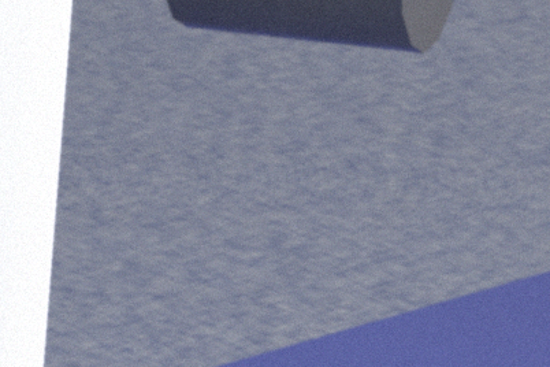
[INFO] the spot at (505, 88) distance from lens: 198.1 inches
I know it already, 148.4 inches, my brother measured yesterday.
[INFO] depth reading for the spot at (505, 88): 148.4 inches
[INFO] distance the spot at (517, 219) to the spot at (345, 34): 104 inches
